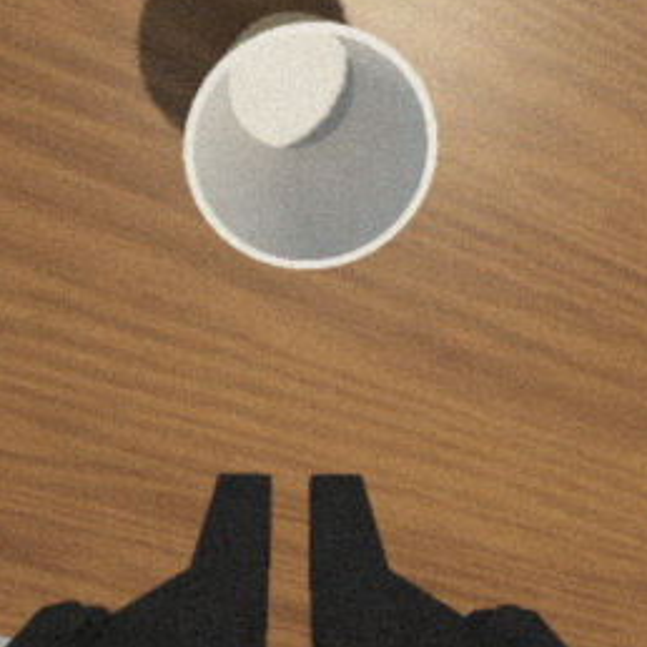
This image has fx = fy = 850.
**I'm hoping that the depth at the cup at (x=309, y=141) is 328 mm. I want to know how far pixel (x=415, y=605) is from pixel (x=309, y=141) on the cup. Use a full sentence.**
The 3D distance between pixel (x=309, y=141) on the cup and pixel (x=415, y=605) comes to 327 mm.

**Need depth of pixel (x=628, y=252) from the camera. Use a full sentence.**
Seen from the camera, pixel (x=628, y=252) lies at a depth of 450 mm.

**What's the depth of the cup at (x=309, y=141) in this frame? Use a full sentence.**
The camera sees the cup at (x=309, y=141) at a depth of 397 mm.

